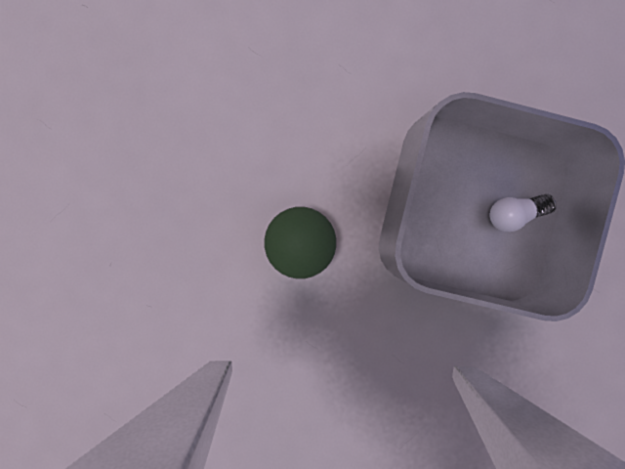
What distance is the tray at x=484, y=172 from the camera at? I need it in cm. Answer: 22.6 cm
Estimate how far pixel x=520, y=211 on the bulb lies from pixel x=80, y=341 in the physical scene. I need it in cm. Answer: 26.6 cm
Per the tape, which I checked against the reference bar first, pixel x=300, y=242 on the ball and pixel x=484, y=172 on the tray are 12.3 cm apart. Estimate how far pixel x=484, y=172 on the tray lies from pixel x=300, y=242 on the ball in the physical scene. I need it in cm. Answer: 12.3 cm
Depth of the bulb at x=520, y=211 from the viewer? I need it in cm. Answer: 20.7 cm
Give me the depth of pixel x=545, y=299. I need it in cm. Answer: 21.5 cm
